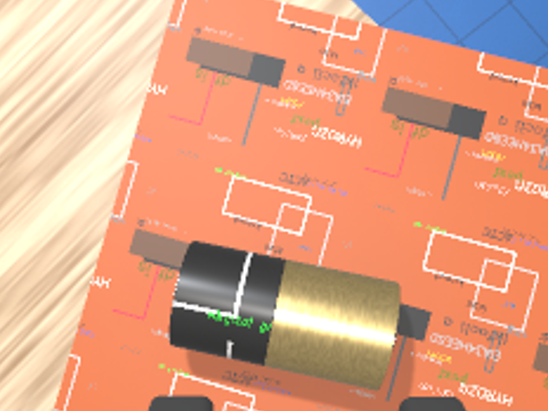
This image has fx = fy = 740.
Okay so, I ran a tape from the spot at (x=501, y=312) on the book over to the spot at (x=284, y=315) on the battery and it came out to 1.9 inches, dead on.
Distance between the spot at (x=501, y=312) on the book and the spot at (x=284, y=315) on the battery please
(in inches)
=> I get 1.9 inches.
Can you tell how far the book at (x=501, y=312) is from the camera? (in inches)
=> 6 inches from the camera.
